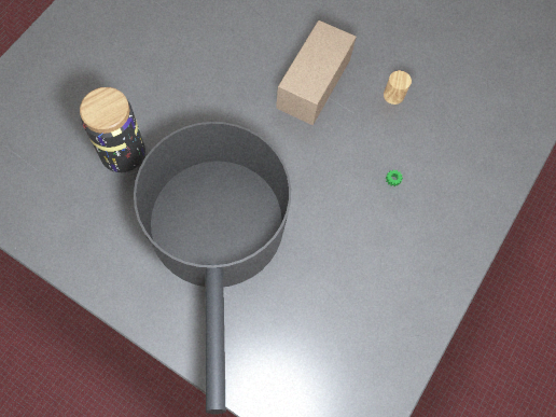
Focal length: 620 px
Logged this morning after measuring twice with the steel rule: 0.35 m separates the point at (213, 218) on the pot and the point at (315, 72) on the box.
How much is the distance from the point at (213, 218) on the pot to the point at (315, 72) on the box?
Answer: 0.35 m
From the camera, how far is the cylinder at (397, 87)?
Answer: 1.25 m
